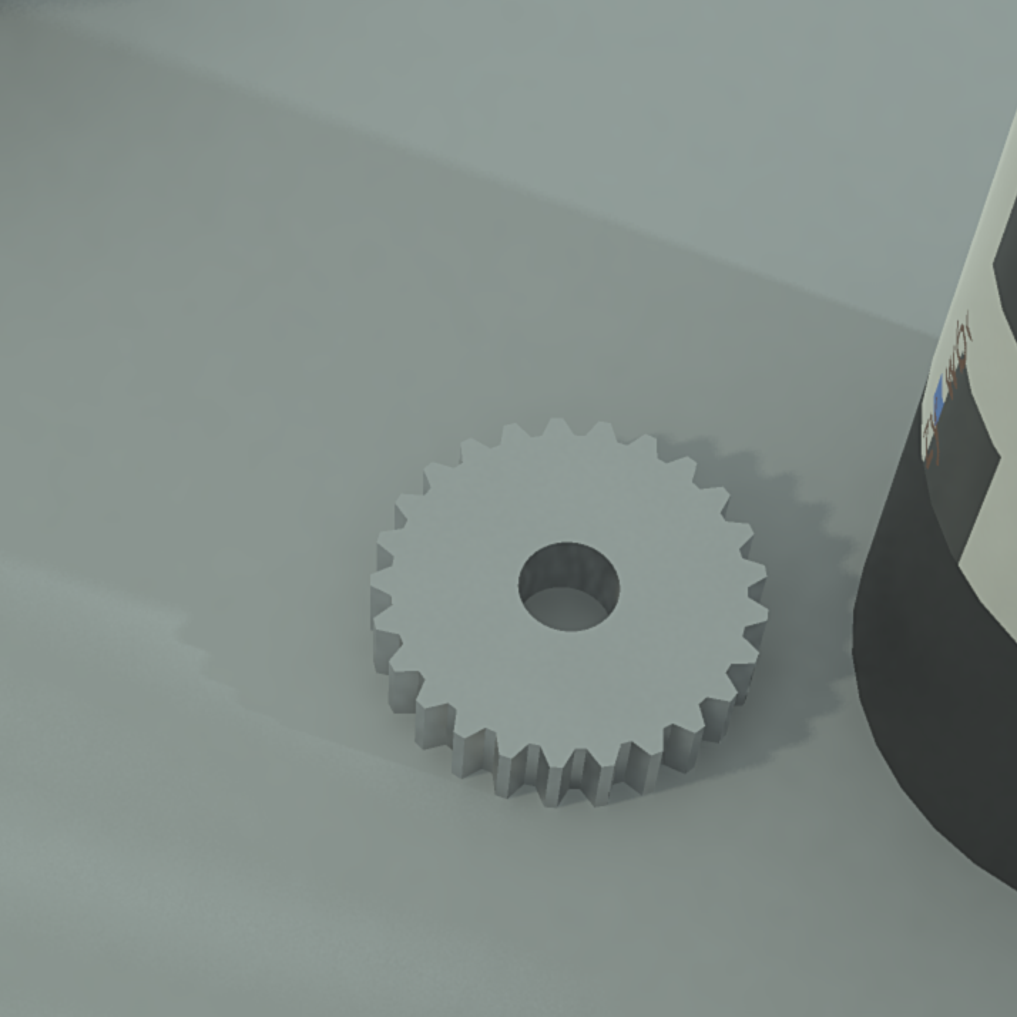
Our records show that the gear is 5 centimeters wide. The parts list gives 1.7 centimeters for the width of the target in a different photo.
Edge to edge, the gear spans 5 centimeters.
